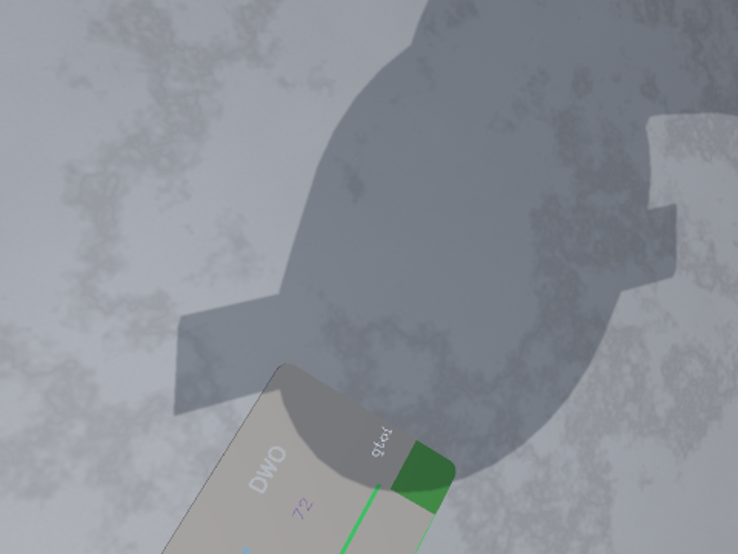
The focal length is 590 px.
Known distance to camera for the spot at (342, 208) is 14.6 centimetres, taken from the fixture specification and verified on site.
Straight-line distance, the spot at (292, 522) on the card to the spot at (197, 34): 11.5 centimetres.
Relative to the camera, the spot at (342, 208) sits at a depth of 14.6 centimetres.
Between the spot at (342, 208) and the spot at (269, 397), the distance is 4.9 centimetres.
